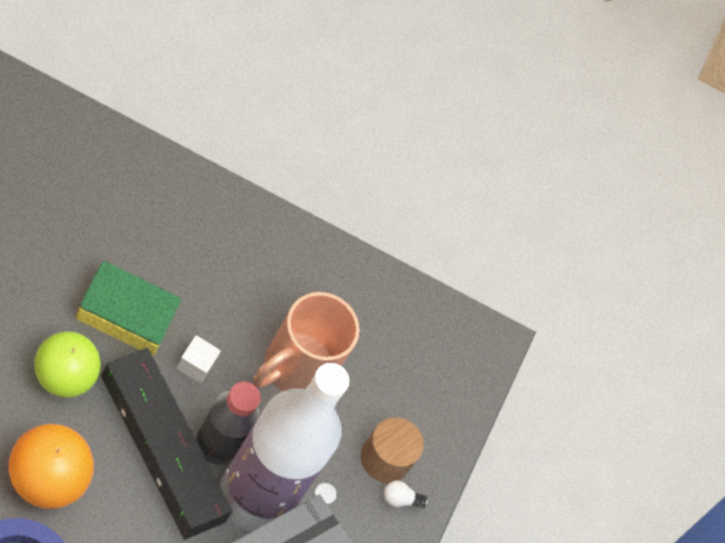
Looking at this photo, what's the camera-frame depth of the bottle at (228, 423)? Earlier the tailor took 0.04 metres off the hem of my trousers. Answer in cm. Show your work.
Actual span ≈ 4.3 cm
Edge pixels: (209, 410), (248, 433)
Apparent span = sqrt((248 - 209)^2 + (433 - 410)^2) = 45 px
Focal length ≈ 2730 px
Distance from the camera = focal length * actual span / apparent span = 2730 * 4.3 / 45 = 260.9 cm
